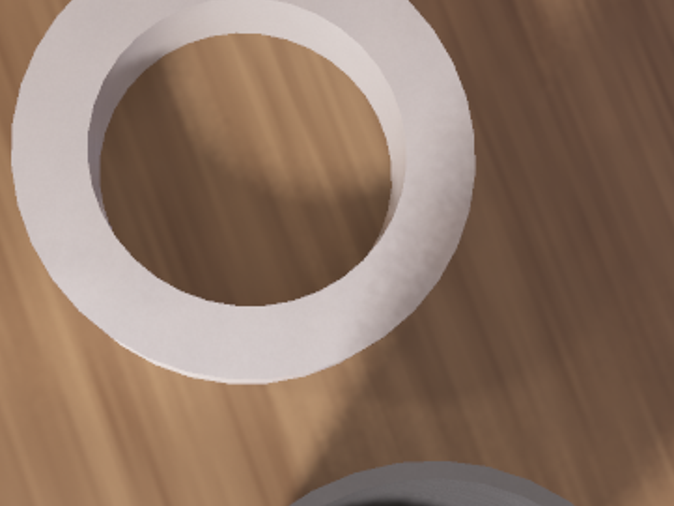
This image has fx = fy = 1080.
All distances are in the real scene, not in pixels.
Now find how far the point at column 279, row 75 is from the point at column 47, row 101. About 6.2 cm.
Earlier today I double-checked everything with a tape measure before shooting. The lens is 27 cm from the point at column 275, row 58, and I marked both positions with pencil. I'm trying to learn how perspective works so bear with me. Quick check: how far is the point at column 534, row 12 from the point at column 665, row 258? About 7.2 cm.
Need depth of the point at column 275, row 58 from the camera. 27 cm.
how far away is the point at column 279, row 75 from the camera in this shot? About 26.9 cm.
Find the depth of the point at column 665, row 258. About 27.2 cm.
